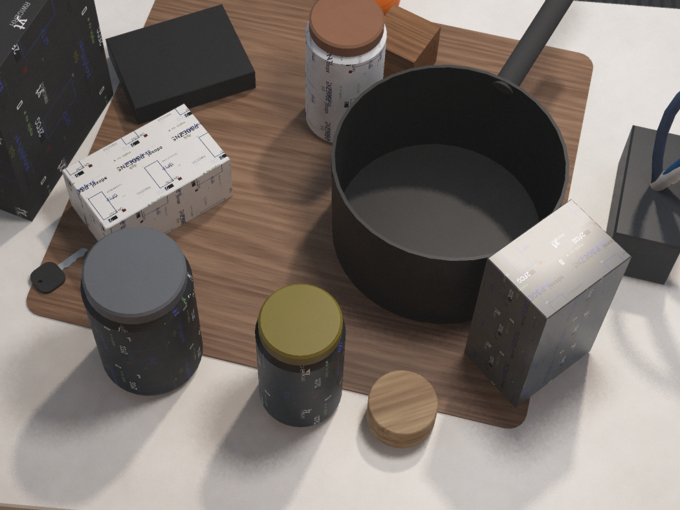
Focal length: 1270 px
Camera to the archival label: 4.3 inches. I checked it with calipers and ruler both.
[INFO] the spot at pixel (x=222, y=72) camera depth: 47.9 inches
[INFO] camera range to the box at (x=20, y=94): 41.3 inches
